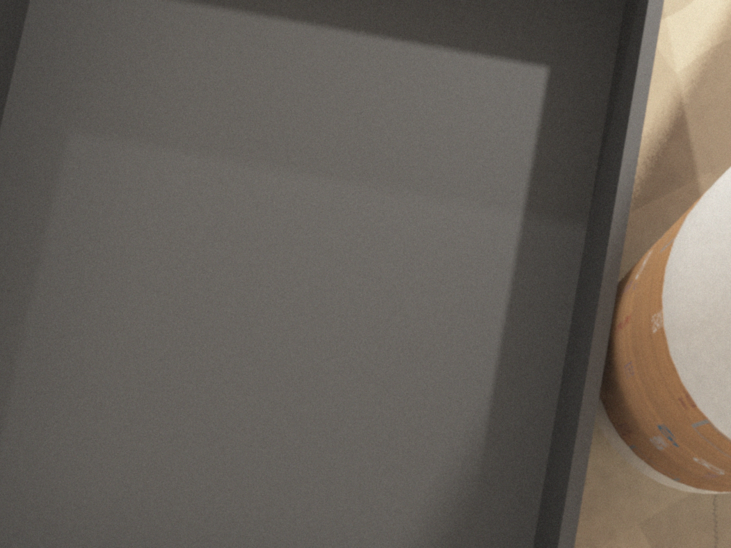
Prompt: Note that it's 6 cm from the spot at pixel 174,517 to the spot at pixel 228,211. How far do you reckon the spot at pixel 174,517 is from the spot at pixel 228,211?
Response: 6 cm.

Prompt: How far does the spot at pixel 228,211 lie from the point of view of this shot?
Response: 31.2 cm.

